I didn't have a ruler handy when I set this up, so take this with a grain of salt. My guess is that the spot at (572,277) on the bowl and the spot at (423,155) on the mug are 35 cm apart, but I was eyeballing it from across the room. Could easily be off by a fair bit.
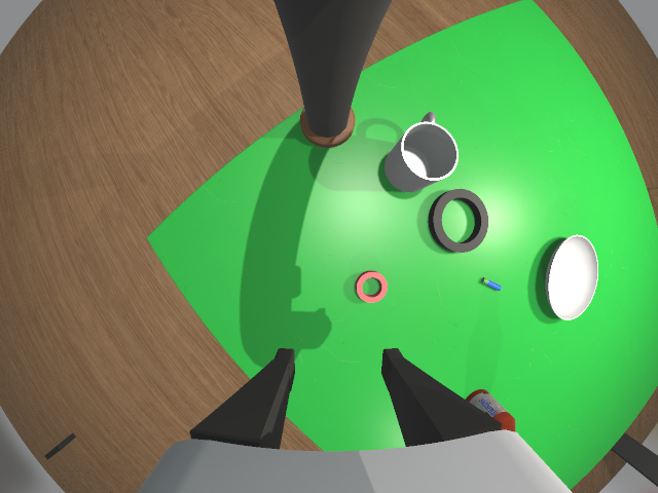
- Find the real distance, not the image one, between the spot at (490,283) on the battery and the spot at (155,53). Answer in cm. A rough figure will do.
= 192
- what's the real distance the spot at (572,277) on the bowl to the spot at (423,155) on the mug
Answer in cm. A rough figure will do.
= 43
